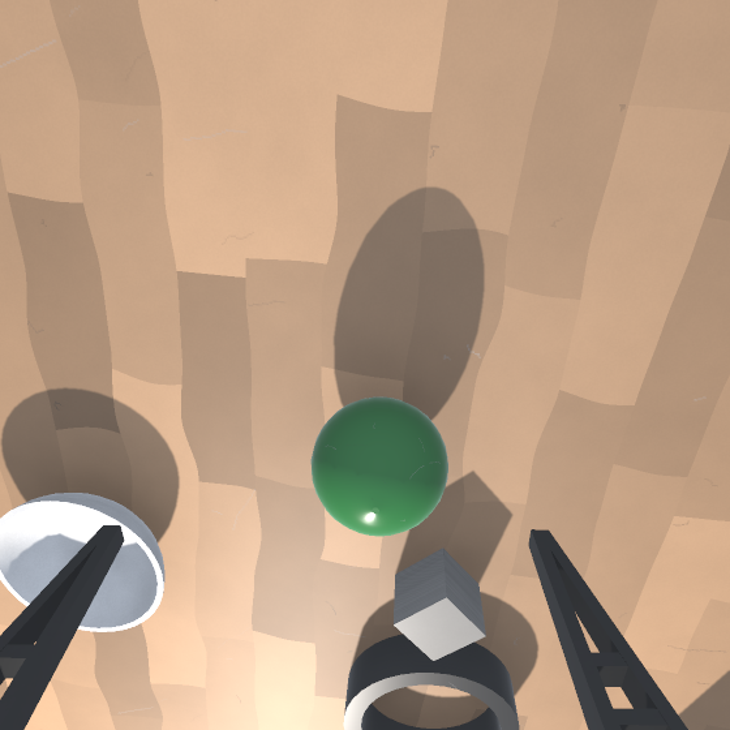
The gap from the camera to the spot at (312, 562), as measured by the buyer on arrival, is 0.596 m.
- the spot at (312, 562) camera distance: 0.596 m
